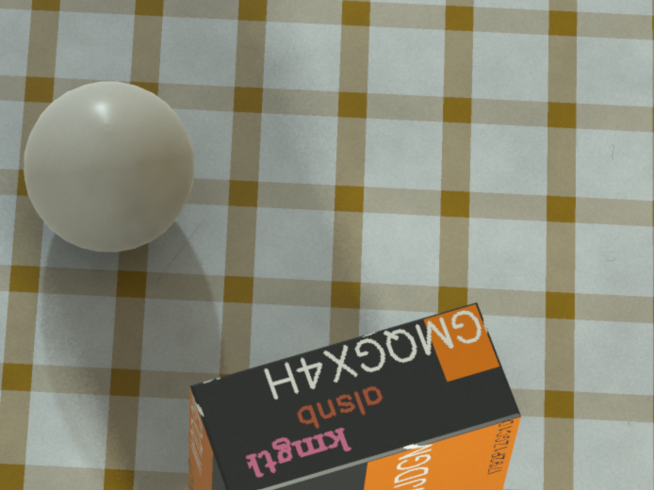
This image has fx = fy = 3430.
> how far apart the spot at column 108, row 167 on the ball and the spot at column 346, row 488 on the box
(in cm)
18.4 cm
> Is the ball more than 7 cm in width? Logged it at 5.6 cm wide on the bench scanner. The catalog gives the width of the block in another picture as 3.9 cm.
no
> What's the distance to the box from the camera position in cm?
97.8 cm
